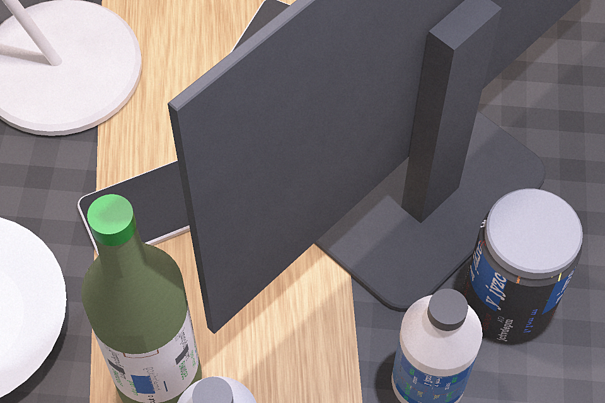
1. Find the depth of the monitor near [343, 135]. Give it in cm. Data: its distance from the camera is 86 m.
86 m can't be right. It looks like about 86.5 centimetres.
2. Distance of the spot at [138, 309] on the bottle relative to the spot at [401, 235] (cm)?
33.2 centimetres
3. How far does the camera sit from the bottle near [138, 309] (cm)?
82.3 centimetres
